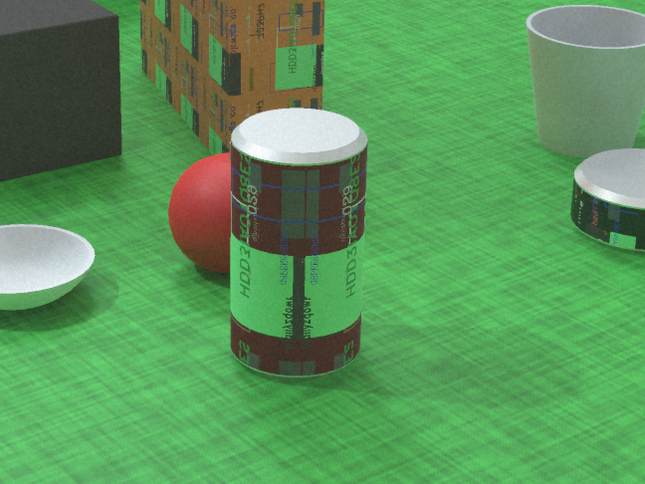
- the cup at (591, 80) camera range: 1093 mm
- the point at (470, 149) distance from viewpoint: 1135 mm
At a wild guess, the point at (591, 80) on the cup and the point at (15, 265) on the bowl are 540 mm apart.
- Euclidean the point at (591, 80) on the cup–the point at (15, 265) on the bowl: 386 mm
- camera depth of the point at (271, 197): 813 mm
